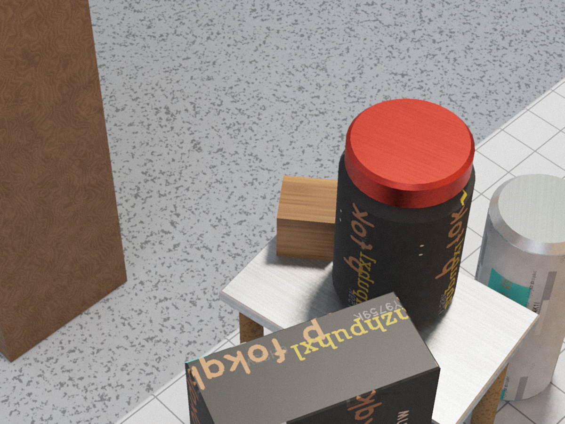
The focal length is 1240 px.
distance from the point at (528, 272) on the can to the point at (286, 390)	7 inches
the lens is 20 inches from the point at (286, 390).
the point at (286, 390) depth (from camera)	20 inches
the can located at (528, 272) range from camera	26 inches
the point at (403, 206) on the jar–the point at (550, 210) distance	5 inches
